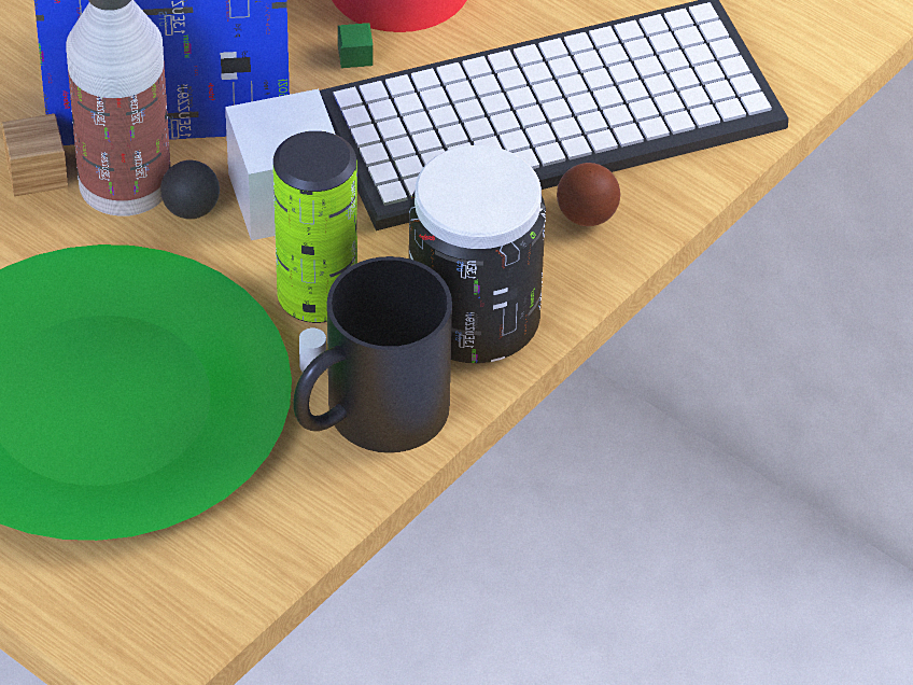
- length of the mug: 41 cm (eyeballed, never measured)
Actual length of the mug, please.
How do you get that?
Depth ≈ 216.0 cm
Opposite edges: (357, 445), (418, 262)
Size in the image = √((418 - 357)² + (445 - 262)²) = 193 px
Focal length ≈ 3420 px
Real size = depth · size in the image / focal length = 216.0 · 193 / 3420 = 12.2 cm
